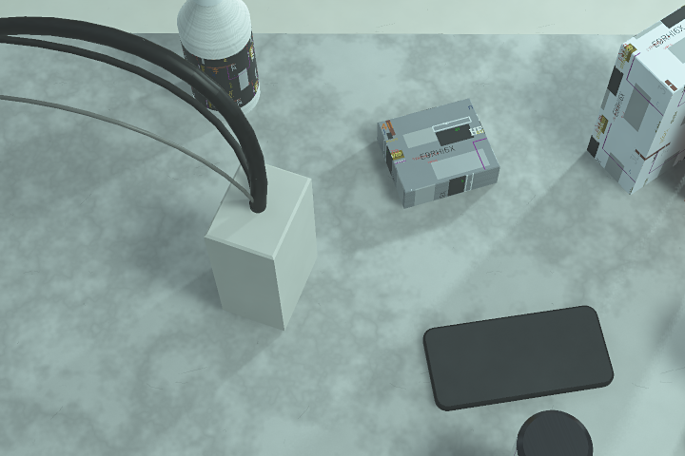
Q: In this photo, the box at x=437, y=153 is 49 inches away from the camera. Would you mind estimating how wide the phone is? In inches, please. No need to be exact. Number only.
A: 4
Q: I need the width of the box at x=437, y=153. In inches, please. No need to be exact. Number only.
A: 5
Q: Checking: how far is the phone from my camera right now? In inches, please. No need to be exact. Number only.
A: 46
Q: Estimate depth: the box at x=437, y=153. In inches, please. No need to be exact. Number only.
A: 49
